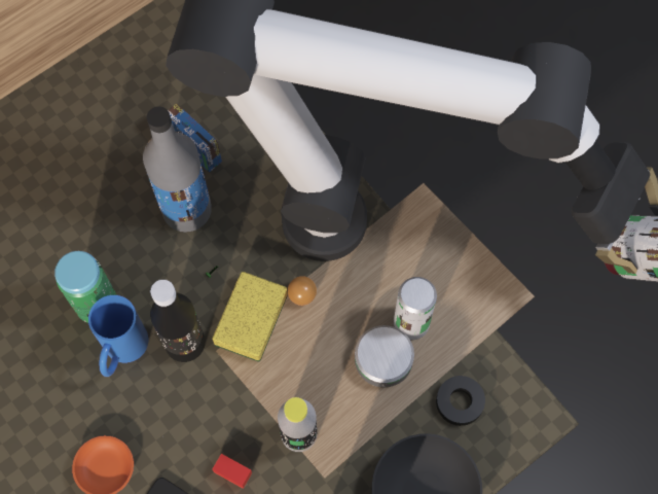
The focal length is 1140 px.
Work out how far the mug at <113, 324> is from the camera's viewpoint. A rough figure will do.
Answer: About 1.7 m.
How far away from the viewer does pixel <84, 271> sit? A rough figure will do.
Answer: I'd say 1.6 m.
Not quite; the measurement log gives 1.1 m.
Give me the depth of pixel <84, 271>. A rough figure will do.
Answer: According to the information above, 1.1 m.
